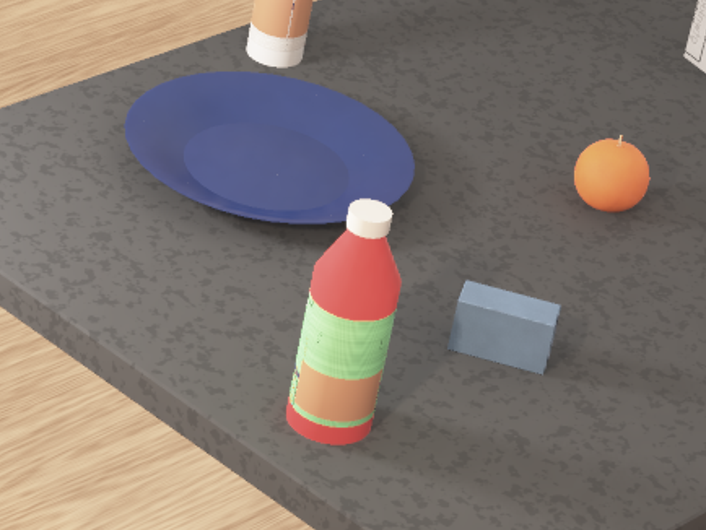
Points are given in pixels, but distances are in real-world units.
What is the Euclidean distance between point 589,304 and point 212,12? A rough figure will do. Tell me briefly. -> They're about 7 feet apart.
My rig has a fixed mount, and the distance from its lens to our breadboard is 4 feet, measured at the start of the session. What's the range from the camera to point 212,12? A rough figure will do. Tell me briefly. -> 16 feet or so.
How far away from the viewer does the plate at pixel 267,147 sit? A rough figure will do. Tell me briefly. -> 9 feet from the camera.
